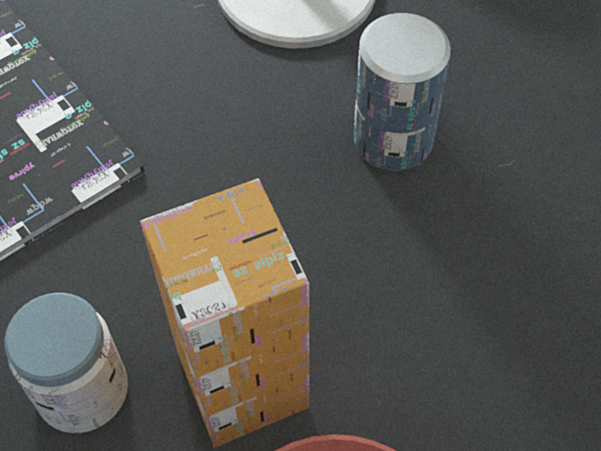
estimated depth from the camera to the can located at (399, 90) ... 70 centimeters
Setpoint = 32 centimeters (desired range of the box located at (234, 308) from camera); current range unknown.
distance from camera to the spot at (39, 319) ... 62 centimeters
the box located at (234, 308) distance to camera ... 52 centimeters
